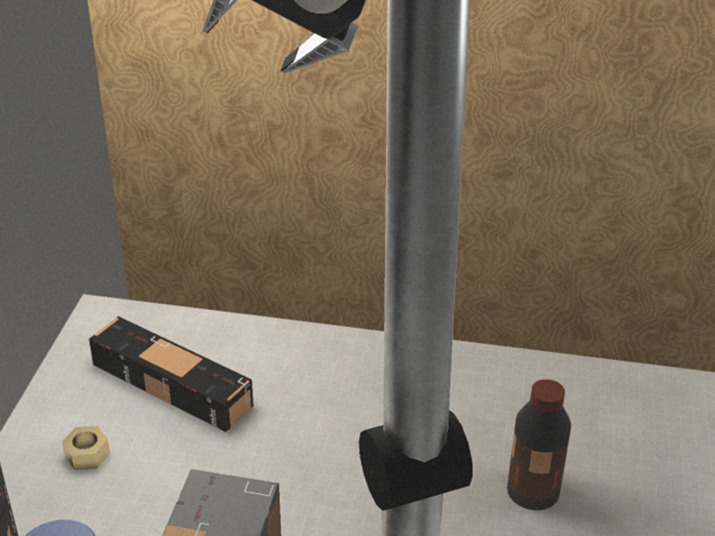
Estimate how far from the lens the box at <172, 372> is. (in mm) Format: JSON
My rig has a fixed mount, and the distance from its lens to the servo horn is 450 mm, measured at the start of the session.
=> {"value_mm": 1183}
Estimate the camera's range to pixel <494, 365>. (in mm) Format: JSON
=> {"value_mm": 1257}
